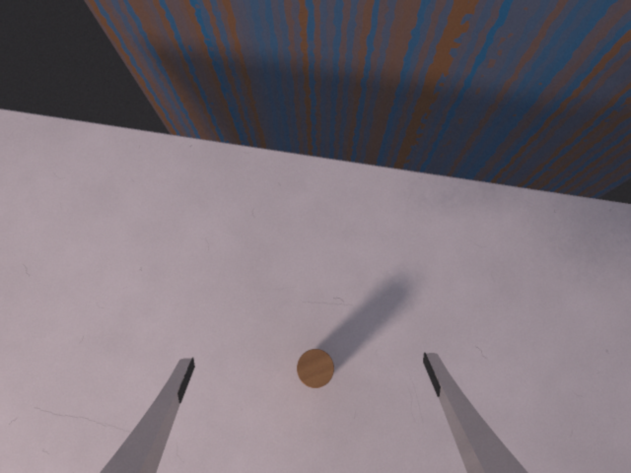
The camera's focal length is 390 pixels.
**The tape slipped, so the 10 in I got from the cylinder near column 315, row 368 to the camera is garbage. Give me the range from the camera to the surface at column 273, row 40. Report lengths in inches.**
The camera is separated from the surface at column 273, row 40 by 22.7 in.

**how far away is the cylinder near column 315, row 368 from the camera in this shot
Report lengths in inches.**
The range from the camera to the cylinder near column 315, row 368 is 9 in.

